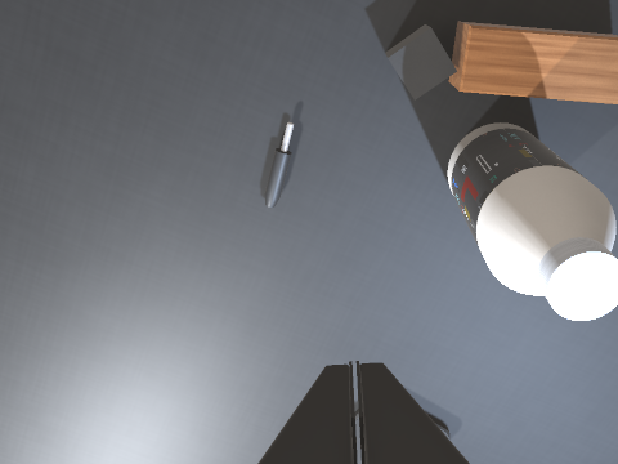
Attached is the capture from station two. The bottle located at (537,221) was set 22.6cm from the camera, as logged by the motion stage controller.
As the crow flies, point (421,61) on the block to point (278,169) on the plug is 10.5cm.
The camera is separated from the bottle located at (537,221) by 22.6cm.
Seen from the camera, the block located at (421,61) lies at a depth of 29.3cm.
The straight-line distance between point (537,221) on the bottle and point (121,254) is 27cm.
